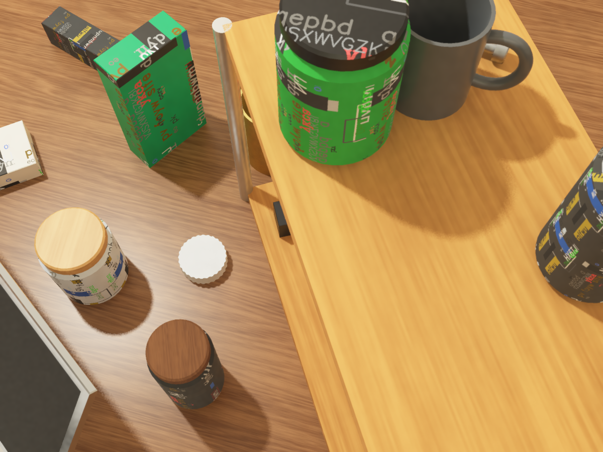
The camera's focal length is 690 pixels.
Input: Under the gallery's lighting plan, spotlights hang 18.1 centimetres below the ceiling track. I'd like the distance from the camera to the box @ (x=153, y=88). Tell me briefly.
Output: Approximately 76.6 centimetres.
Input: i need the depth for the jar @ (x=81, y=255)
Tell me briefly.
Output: Close to 70.7 centimetres.
